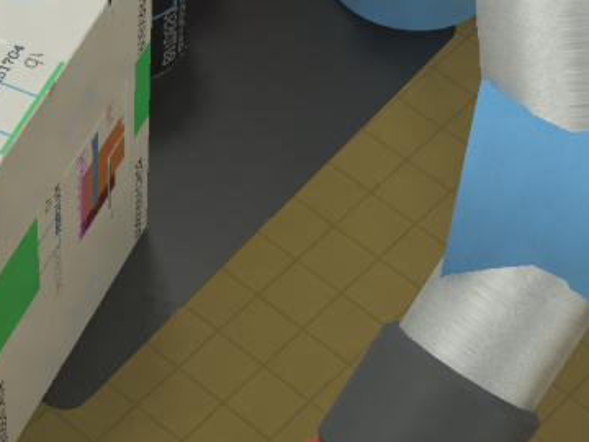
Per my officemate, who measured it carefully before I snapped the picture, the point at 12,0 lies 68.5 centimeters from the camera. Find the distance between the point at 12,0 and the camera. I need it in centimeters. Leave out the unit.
68.5
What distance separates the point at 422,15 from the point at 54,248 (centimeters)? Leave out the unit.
22.6
